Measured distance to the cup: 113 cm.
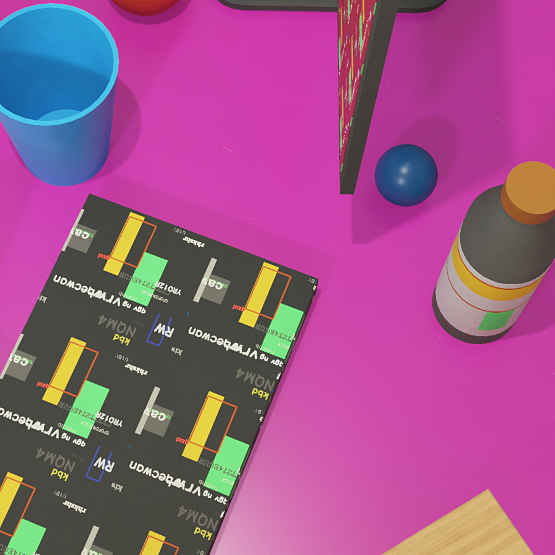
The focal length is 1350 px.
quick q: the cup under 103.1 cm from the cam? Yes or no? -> No.
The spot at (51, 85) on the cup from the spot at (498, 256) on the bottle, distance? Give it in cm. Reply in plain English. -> I get 40.9 cm.
